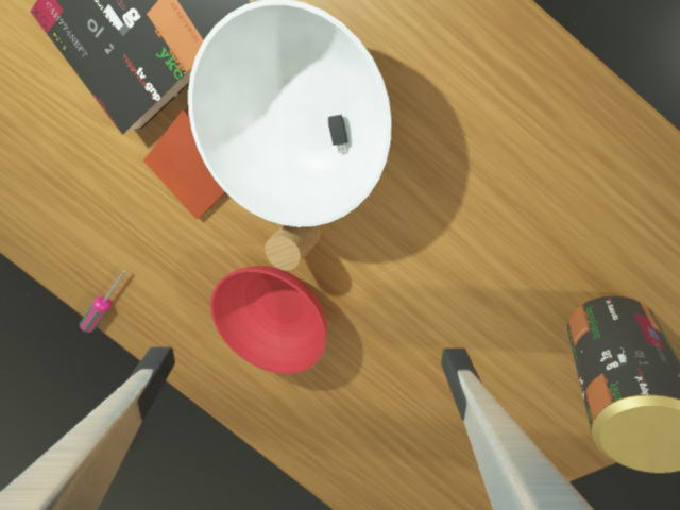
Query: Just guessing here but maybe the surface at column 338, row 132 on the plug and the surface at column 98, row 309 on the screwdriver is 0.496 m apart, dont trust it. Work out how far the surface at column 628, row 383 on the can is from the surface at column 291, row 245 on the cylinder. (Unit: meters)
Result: 0.263
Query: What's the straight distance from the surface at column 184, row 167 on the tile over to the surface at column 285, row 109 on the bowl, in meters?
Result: 0.127
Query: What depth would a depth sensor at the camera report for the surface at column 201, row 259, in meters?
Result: 0.481
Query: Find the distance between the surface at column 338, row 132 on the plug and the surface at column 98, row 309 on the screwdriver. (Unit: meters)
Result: 0.408
